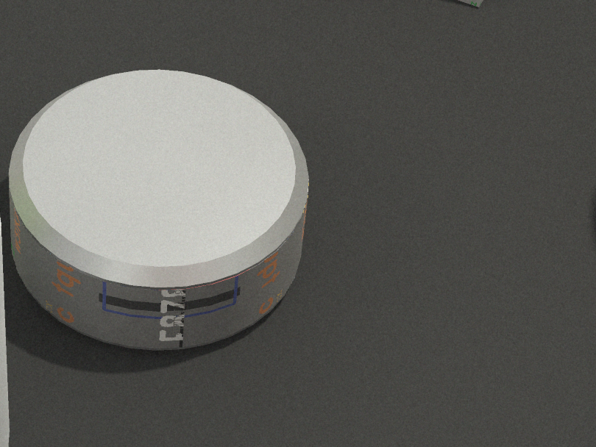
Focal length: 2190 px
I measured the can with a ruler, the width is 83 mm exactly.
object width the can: 83 mm
